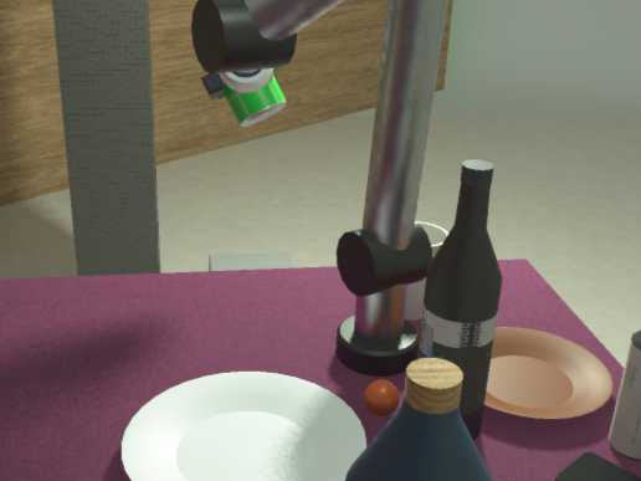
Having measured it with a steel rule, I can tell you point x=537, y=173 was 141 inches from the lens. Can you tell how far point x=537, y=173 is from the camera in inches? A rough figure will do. 141 inches
